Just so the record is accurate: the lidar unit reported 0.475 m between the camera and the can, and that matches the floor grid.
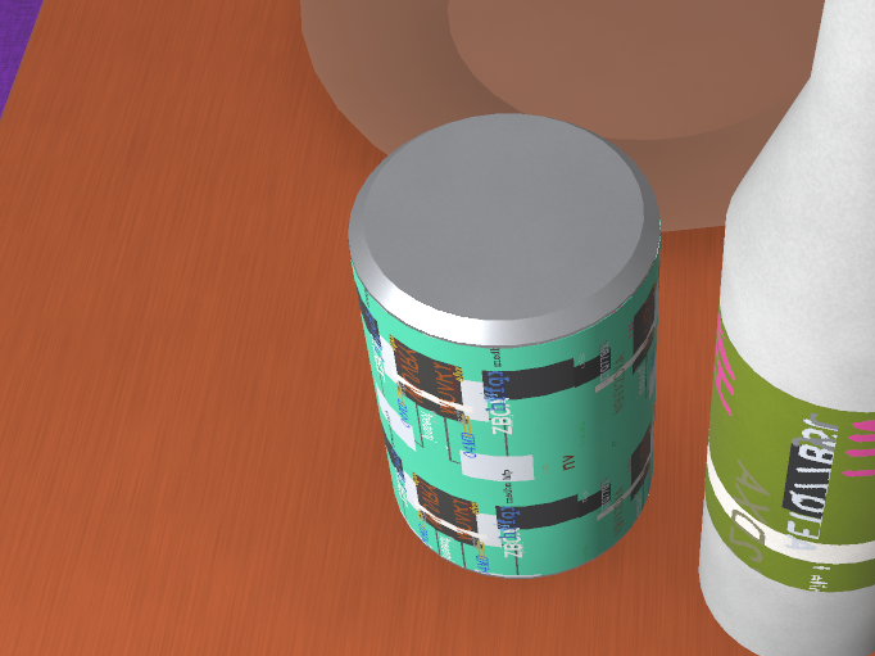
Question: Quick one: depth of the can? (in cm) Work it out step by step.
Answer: Depth ≈ 47.5 cm (as stated)
There's nothing to calculate: the depth is 47.5 cm.
